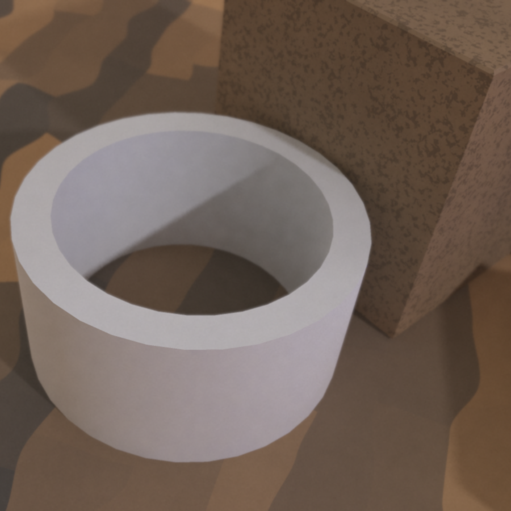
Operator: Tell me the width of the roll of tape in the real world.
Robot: Something like 0.091 m.
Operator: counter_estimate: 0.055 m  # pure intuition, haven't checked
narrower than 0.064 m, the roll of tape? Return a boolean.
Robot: false
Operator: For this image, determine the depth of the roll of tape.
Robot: I'd estimate 0.16 m.
